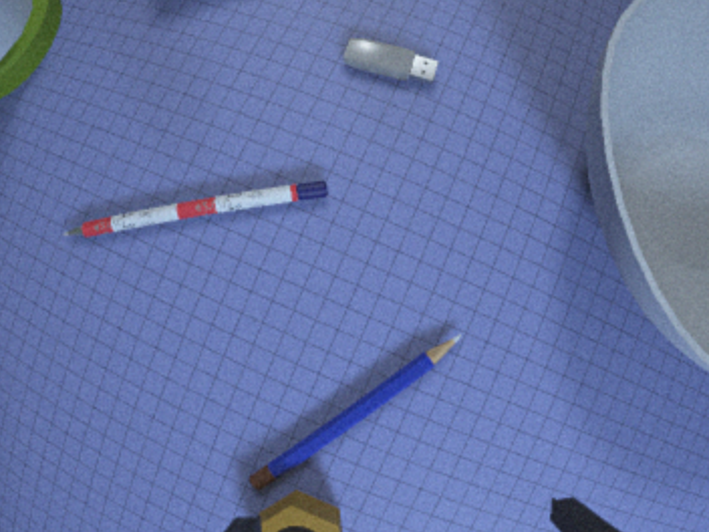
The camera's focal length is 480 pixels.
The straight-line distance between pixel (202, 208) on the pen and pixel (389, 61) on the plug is 11.2 centimetres.
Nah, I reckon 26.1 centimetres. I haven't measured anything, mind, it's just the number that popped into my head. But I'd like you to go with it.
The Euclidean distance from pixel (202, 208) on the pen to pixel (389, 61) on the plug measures 11.2 centimetres.
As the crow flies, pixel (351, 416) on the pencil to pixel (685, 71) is 25.3 centimetres.
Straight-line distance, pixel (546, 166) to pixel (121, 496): 27.1 centimetres.
